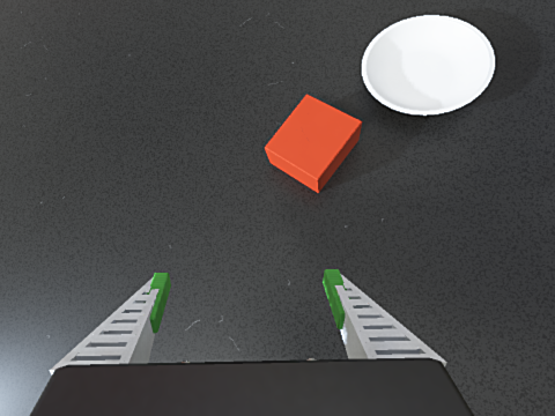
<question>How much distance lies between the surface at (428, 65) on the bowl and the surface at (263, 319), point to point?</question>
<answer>Straight line: 22.9 centimeters.</answer>
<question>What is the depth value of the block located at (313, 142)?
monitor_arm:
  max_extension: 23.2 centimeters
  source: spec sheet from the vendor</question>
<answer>The depth is 21.9 centimeters.</answer>
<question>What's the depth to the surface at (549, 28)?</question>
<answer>24.8 centimeters or so.</answer>
